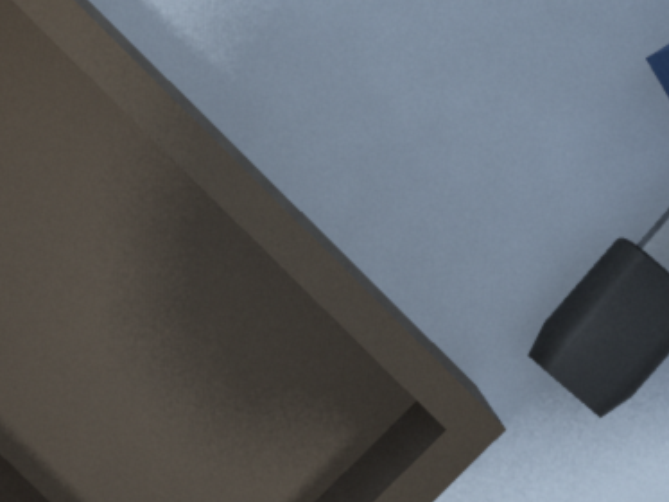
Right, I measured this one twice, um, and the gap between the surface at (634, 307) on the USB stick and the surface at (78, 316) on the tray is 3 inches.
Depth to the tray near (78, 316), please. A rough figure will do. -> 6 inches
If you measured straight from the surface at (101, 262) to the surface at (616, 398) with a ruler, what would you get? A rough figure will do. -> 3 inches
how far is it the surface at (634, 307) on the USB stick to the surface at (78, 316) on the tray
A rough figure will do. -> 3 inches
